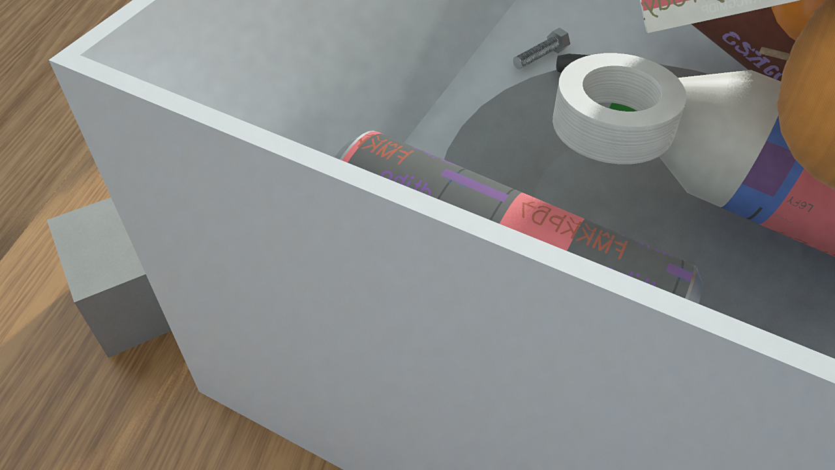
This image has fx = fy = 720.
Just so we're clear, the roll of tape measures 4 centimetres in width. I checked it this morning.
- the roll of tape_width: 4 centimetres.
